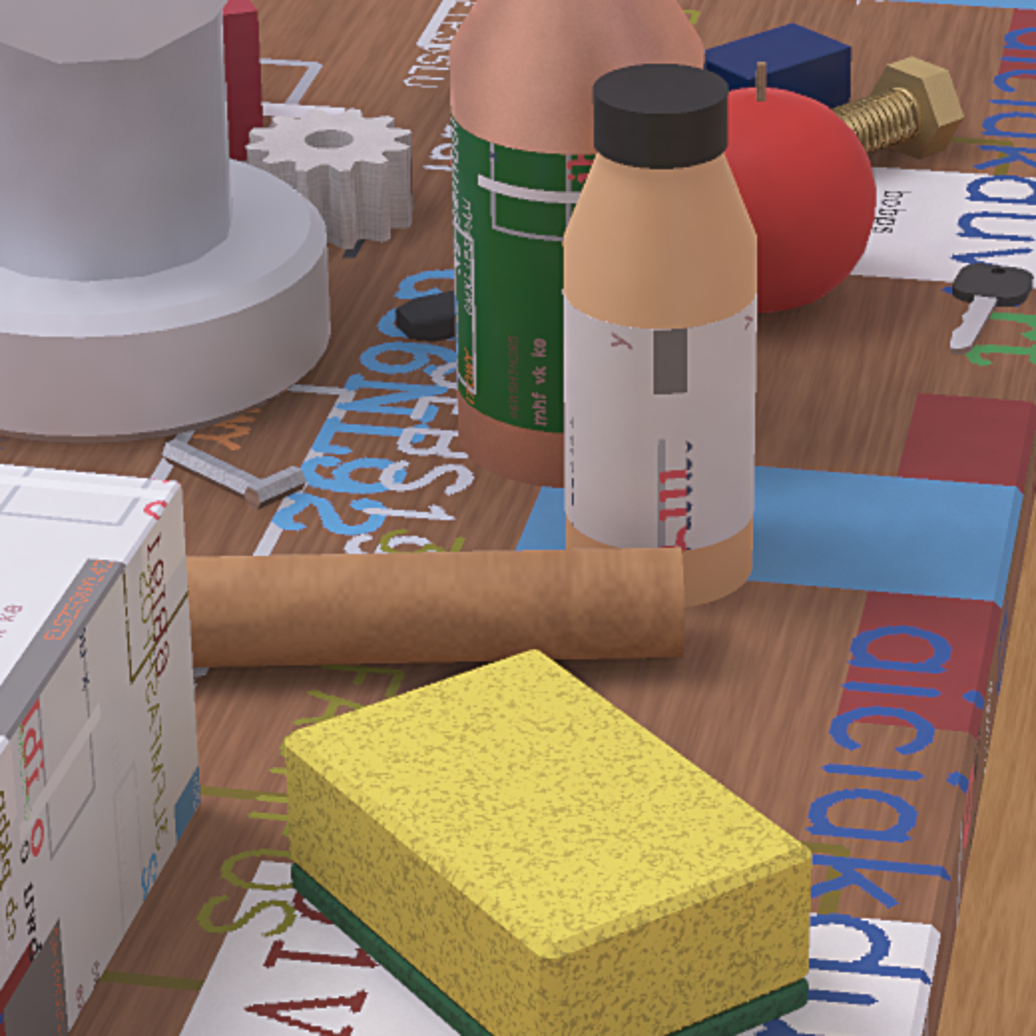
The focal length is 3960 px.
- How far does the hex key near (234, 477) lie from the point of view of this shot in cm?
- 95.8 cm
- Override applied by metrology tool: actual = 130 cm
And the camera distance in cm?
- 130 cm
